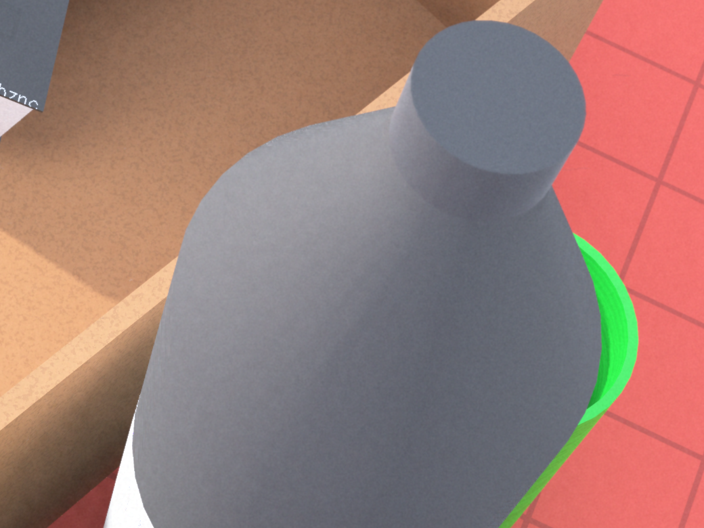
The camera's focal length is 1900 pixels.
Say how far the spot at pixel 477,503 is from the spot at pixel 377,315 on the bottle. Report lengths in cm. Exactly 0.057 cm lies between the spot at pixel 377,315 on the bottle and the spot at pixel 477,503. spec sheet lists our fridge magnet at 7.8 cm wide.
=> About 5 cm, going by the photo. Is 0.057 cm a typo?
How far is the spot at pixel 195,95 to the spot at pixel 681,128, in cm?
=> 18.3 cm
